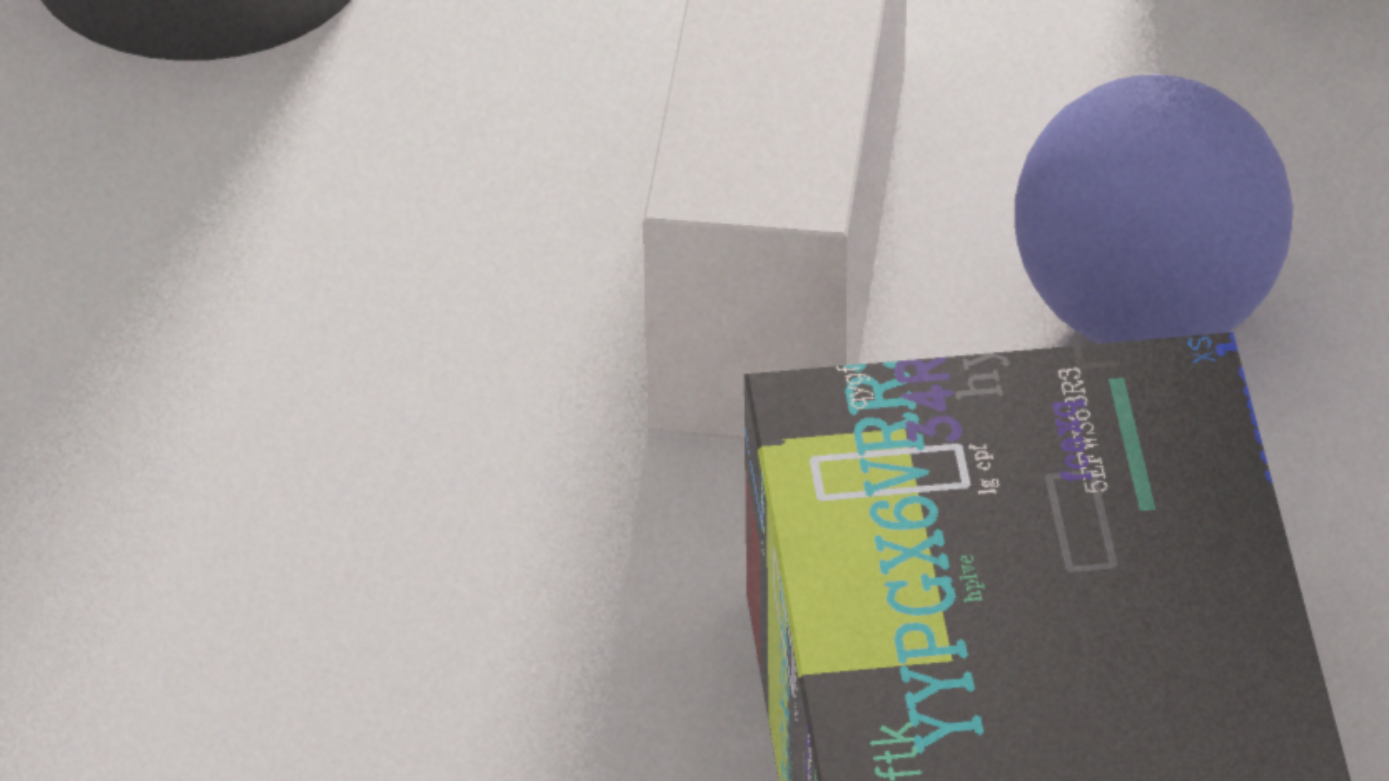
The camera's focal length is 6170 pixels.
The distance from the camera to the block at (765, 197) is 1.2 m.
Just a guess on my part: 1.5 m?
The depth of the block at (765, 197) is 1.2 m.
